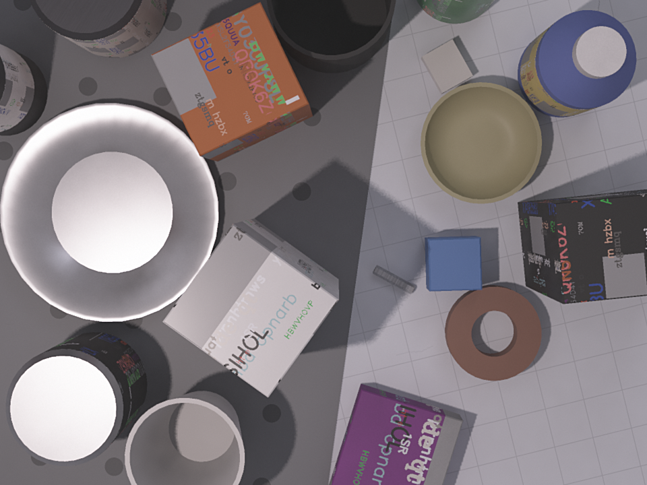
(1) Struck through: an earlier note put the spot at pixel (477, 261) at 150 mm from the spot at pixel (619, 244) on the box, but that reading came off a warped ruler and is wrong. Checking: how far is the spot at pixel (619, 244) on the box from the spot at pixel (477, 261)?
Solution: I get 139 mm.
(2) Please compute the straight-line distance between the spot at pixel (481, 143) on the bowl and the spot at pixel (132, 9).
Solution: The distance is about 263 mm.
